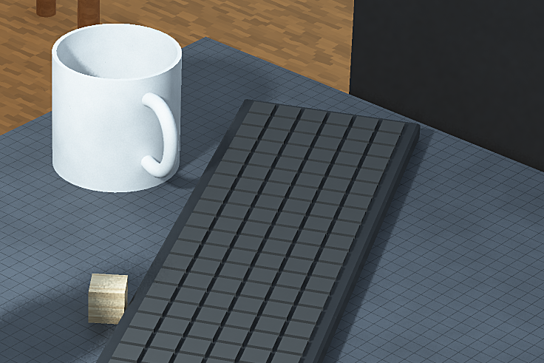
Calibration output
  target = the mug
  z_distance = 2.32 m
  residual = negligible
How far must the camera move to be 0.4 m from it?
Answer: 1.92 m
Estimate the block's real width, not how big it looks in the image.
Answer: 0.03 m
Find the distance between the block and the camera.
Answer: 2.16 m
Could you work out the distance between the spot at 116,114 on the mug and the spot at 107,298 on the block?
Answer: 0.22 m
